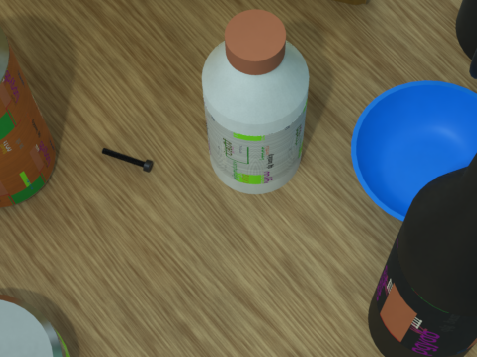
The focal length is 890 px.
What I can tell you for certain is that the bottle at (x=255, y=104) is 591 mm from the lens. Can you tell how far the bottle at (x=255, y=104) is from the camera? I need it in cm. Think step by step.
Distance from the camera = 59.1 cm (from the question)
There's nothing to calculate: the depth is 59.1 cm.
